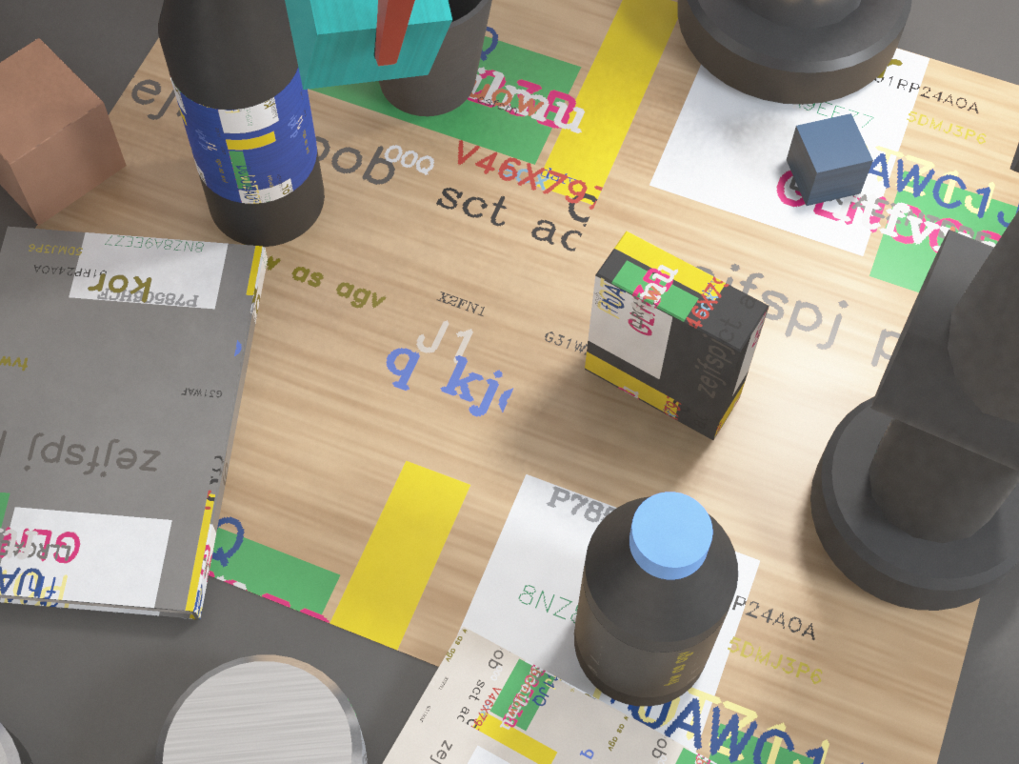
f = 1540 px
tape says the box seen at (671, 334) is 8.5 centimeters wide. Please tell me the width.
8.5 centimeters
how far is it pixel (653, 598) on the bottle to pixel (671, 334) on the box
roughly 15.2 centimeters
